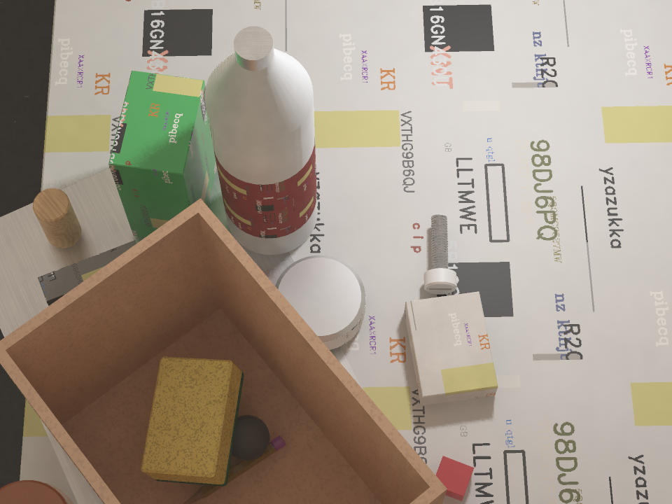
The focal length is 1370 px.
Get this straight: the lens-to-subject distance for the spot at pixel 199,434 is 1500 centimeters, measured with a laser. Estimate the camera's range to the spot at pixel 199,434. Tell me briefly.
I think there's been a mix-up: it looks like 115.8 centimeters, not 1500 centimeters.
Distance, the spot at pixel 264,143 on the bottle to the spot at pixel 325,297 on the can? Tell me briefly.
Roughly 20.8 centimeters.
